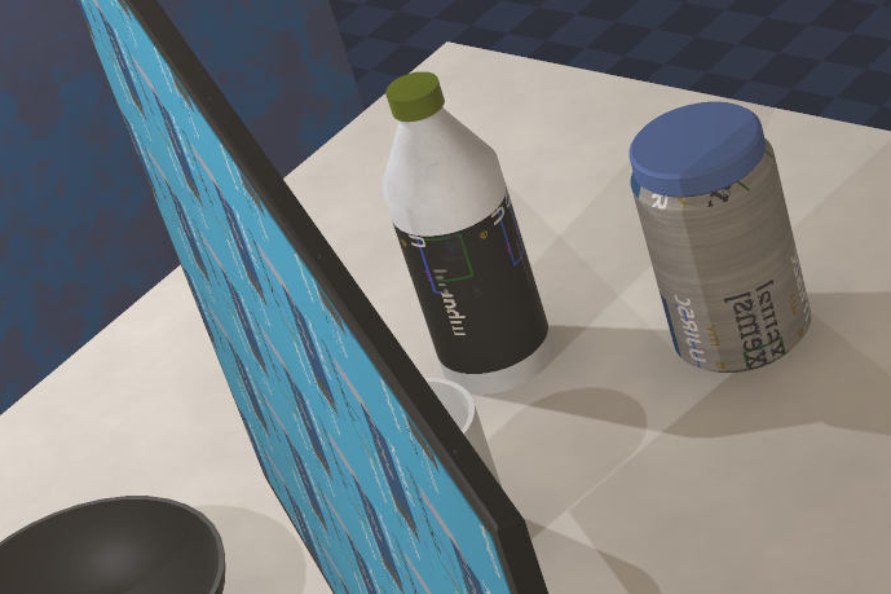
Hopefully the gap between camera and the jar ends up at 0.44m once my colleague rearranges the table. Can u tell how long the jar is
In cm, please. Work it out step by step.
Distance ~ 162.2 cm
Edges: (686, 105), (752, 369)
Span in pixels = sqrt((752 - 686)**2 + (369 - 105)**2) = 272 px
Focal length ~ 2910 px
Actual span = distance * span in pixels / focal length = 162.2 * 272 / 2910 = 15.2 cm
